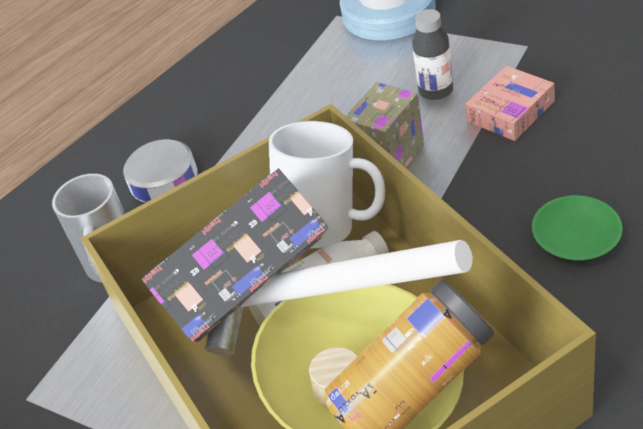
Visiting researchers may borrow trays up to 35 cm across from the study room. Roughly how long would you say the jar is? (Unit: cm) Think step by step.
Depth ≈ 72.8 cm
Edge pixels: (344, 428), (469, 305)
Size in pixels = √((469 - 344)² + (428 - 305)²) = 175 px
Focal length ≈ 950 px
True size = depth · size in pixels / focal length = 72.8 · 175 / 950 = 13.4 cm
